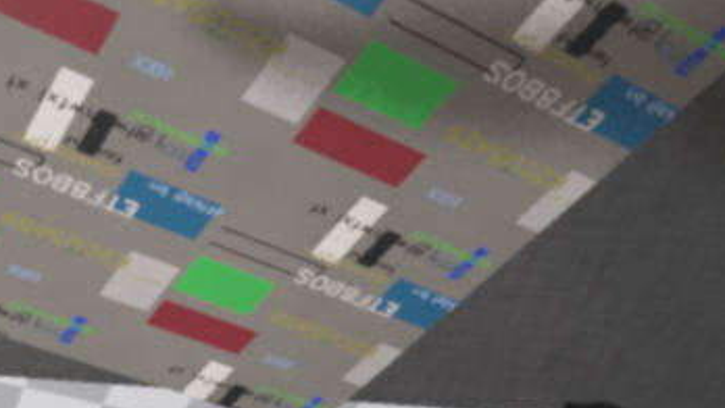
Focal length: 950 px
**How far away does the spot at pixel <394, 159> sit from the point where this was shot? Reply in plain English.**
The spot at pixel <394, 159> sits 24.6 cm from the camera.

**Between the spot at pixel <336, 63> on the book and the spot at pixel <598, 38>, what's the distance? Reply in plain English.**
Between the spot at pixel <336, 63> on the book and the spot at pixel <598, 38>, the distance is 6 cm.

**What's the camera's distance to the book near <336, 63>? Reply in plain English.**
Seen from the camera, the book near <336, 63> lies at a depth of 22.2 cm.

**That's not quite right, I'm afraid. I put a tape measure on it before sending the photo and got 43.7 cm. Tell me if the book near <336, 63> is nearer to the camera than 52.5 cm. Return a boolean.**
True

